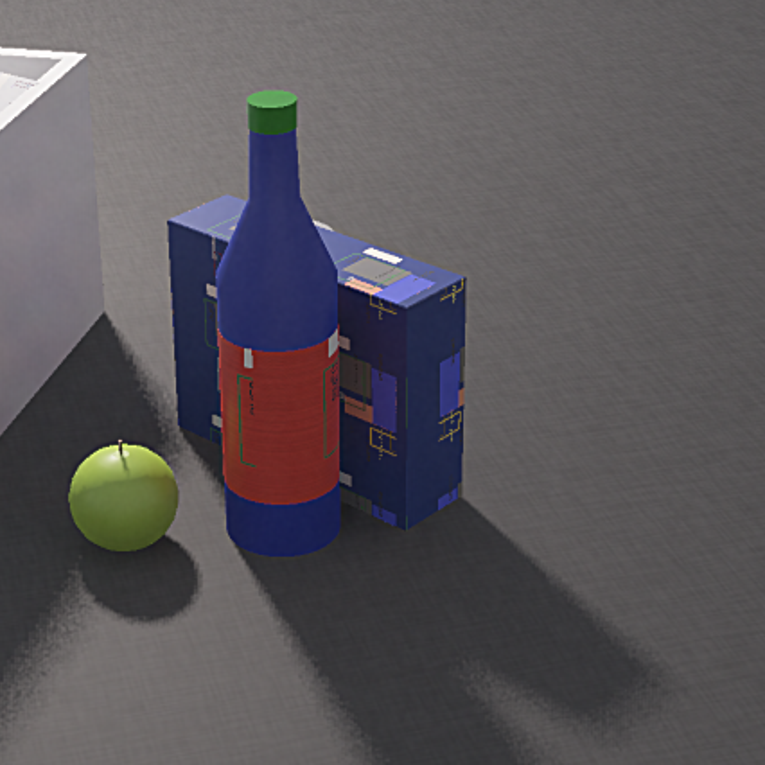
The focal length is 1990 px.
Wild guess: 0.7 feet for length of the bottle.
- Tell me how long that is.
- I'd put the bottle at 1 foot.
